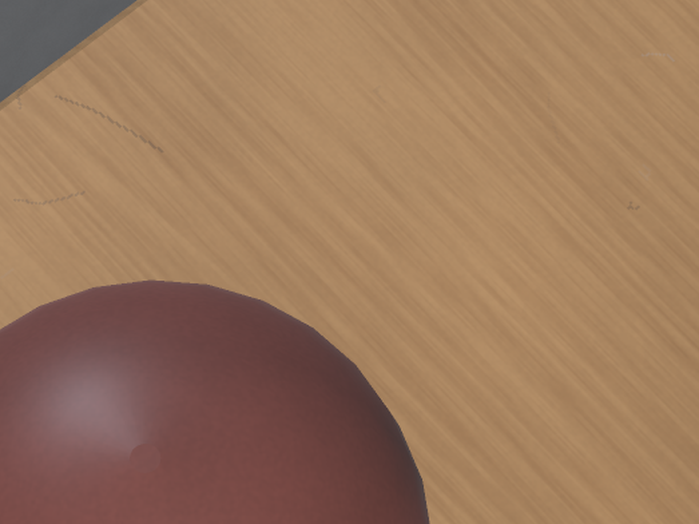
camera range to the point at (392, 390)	0.393 m
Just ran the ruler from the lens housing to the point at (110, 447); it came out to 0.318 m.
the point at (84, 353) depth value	0.327 m
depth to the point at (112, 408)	0.32 m
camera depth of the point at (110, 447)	0.318 m
